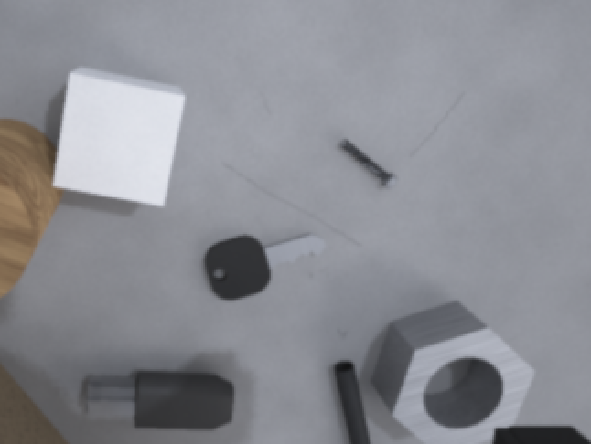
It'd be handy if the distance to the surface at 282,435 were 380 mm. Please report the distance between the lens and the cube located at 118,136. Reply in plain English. 155 mm, roughly.
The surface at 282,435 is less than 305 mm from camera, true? Yep.
